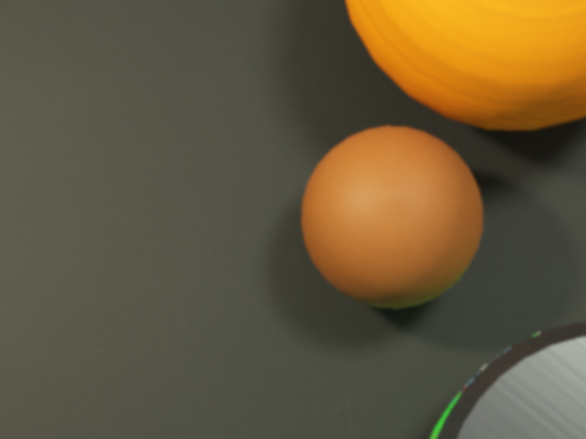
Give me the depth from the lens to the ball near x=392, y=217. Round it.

about 0.32 meters

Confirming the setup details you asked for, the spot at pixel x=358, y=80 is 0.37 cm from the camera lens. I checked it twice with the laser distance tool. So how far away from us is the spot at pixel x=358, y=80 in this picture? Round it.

About 0.37 meters, going by the photo. Is 0.37 cm a typo?

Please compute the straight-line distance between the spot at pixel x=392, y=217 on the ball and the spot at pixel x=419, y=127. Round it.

about 0.06 meters

